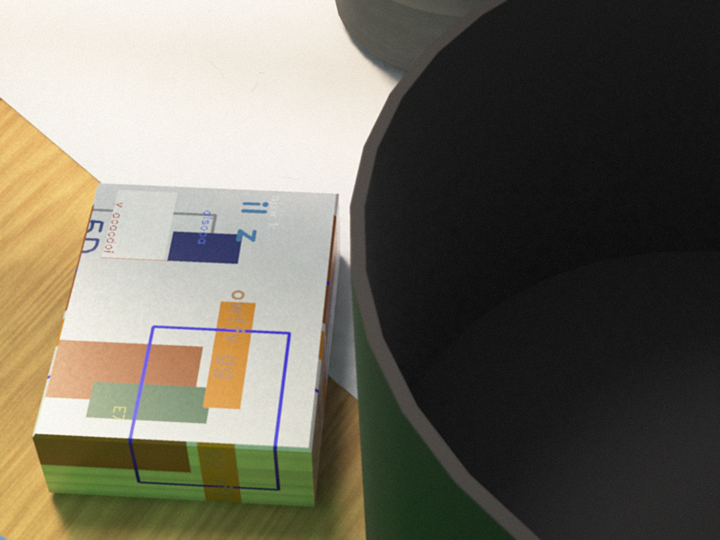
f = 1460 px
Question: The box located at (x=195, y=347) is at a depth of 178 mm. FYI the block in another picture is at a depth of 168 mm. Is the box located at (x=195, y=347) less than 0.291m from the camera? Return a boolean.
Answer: true

